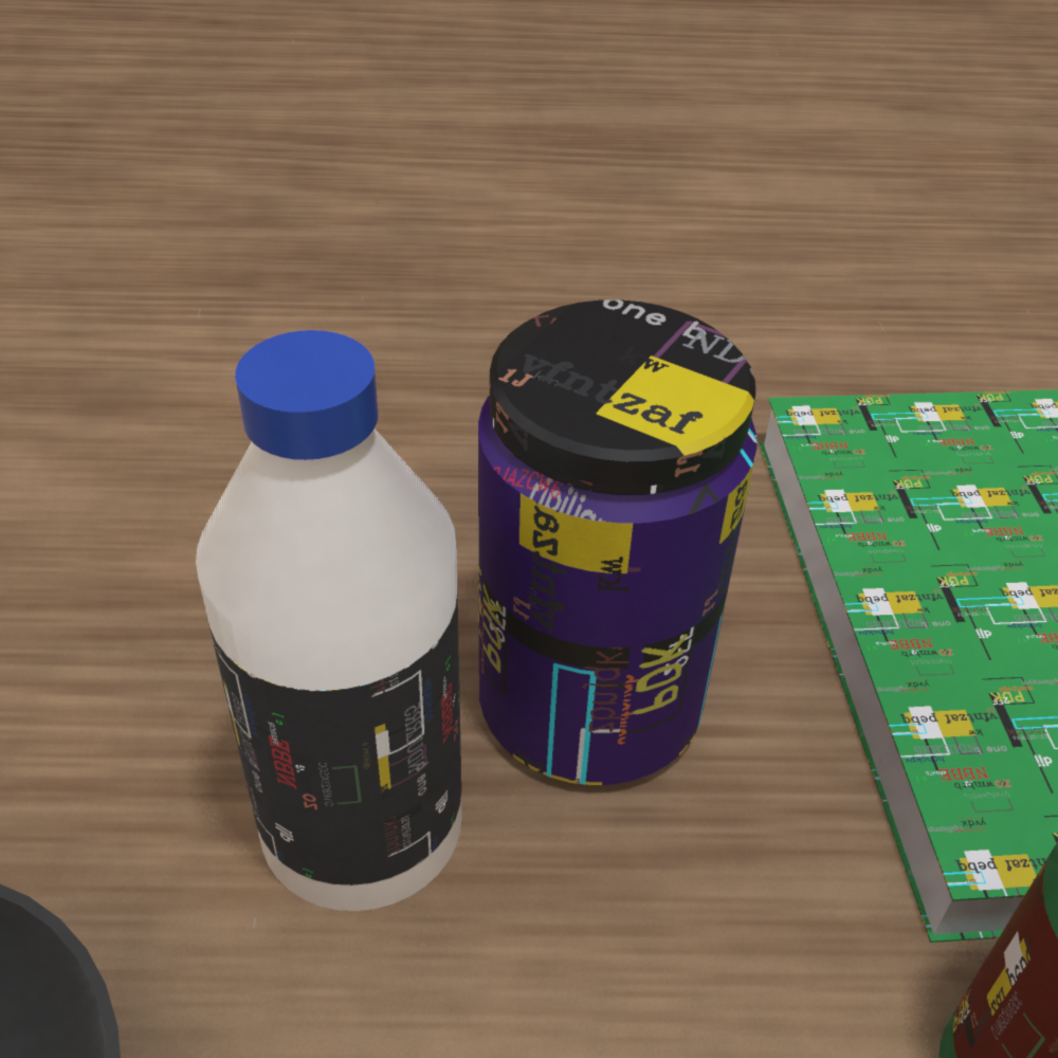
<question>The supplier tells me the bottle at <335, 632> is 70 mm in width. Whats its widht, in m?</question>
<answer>0.07 meters</answer>
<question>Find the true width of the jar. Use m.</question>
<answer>0.084 meters</answer>
